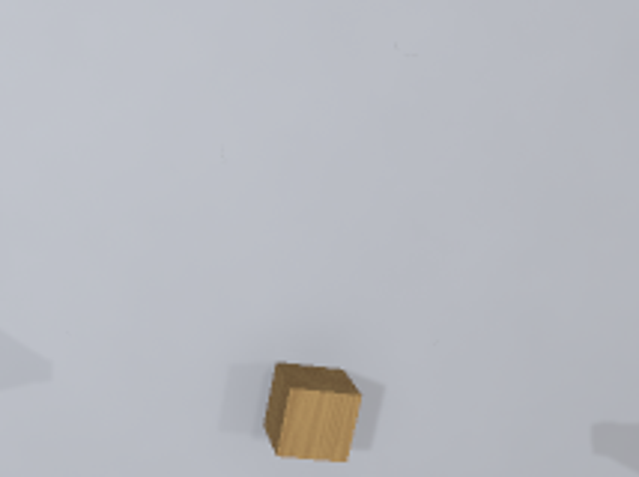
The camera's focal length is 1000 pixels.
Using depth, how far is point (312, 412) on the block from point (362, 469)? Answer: approx. 6.3 cm
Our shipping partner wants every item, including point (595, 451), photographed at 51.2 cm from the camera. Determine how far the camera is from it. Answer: approx. 48.4 cm
